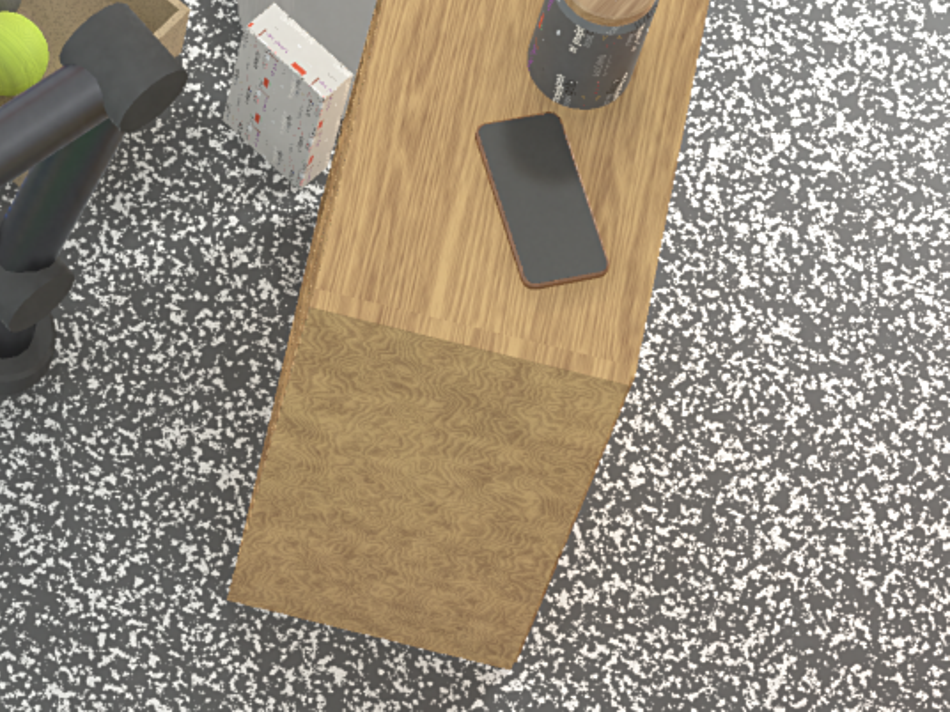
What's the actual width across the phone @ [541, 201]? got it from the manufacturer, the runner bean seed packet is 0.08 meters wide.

0.07 meters

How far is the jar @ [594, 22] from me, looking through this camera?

3.92 meters

